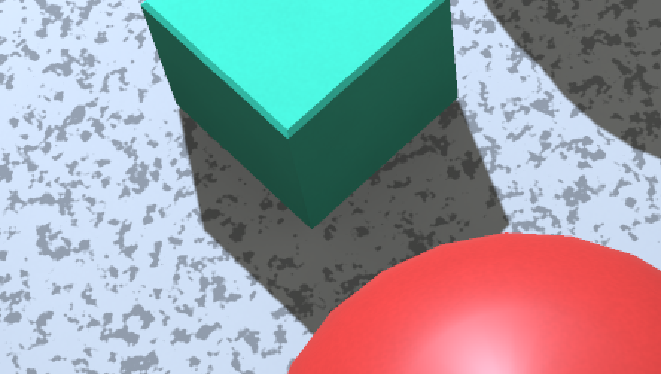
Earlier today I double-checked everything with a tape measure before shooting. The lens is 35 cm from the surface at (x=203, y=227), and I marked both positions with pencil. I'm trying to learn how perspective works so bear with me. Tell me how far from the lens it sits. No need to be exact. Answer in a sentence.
The distance from the camera to the surface at (x=203, y=227) is 35 cm.
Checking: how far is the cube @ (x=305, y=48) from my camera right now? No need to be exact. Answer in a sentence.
The distance from the camera to the cube @ (x=305, y=48) is 32 cm.
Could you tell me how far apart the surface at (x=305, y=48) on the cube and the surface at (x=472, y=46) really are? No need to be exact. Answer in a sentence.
Taking depth into account, the surface at (x=305, y=48) on the cube and the surface at (x=472, y=46) are 5 cm apart.
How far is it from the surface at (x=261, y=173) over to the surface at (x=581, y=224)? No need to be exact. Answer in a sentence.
The Euclidean distance from the surface at (x=261, y=173) to the surface at (x=581, y=224) measures 6 cm.
